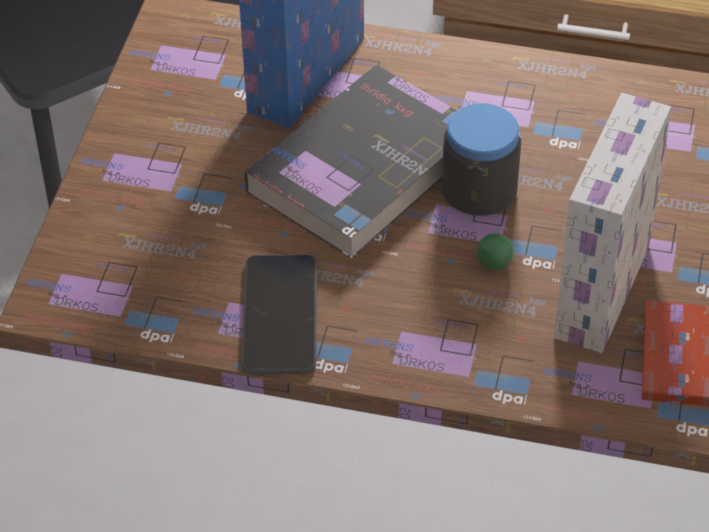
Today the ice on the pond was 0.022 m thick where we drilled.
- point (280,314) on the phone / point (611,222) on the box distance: 0.38 m
